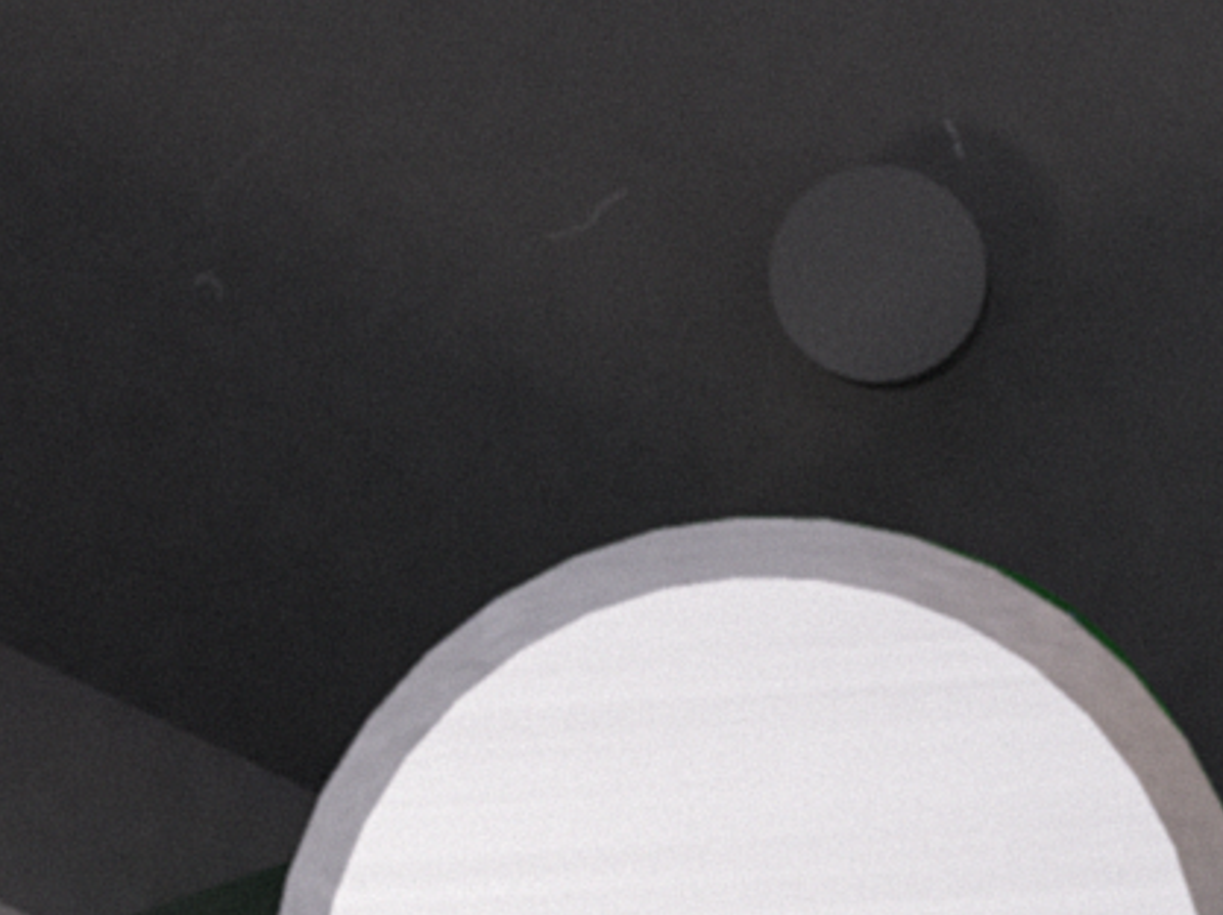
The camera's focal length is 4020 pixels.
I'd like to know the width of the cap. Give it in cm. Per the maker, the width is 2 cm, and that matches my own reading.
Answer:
You said it's 2 centimeters.
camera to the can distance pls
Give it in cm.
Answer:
It's 25.2 centimeters away.
